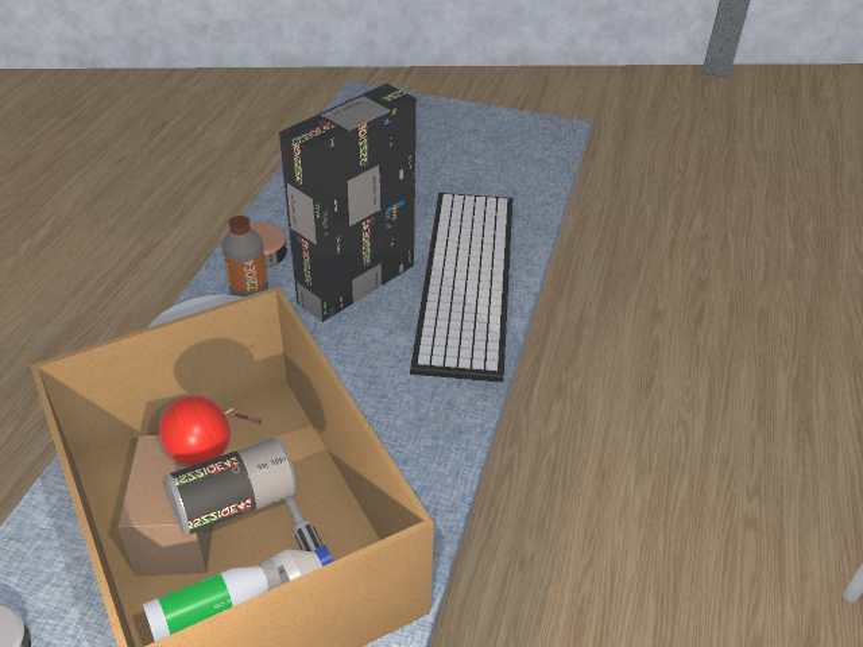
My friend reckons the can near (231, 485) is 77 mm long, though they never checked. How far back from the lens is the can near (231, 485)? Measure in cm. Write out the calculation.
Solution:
Physical span ≈ 12.3 cm
Edge pixels: (173, 506), (290, 464)
Apparent span = √((290 - 173)² + (506 - 464)²) = 124 px
Focal length ≈ 890 px
Depth = focal length × physical span / apparent span = 890 × 12.3 / 124 = 88.3 cm
